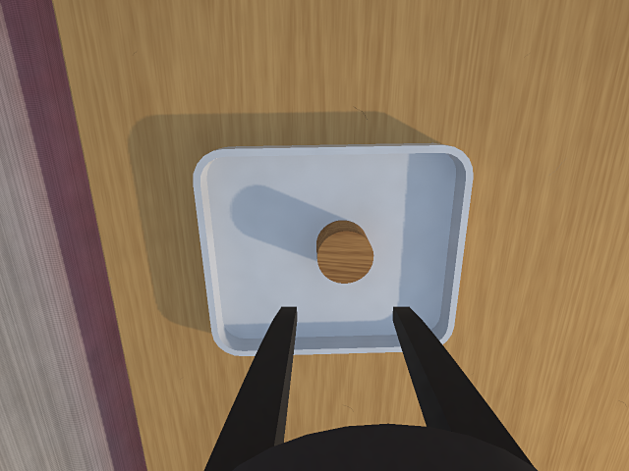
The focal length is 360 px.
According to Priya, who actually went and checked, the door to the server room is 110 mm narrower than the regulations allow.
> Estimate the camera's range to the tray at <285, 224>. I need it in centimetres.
25.5 centimetres
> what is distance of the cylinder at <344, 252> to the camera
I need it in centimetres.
23.5 centimetres
